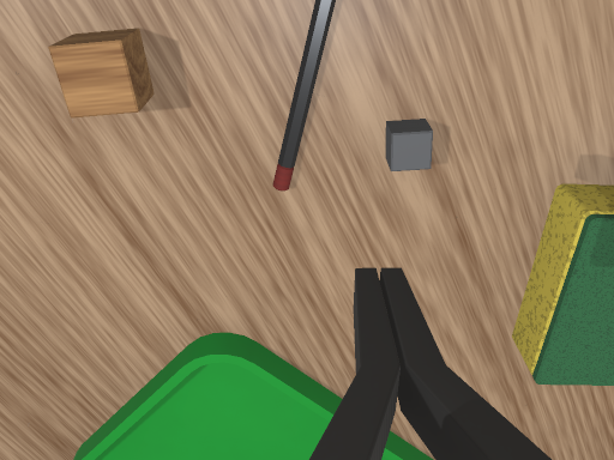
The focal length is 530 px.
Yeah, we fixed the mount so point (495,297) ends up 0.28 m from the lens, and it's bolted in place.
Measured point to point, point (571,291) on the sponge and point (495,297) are 0.05 m apart.
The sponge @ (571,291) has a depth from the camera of 0.23 m.
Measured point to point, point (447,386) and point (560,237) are 0.2 m apart.
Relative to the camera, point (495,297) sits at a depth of 0.28 m.
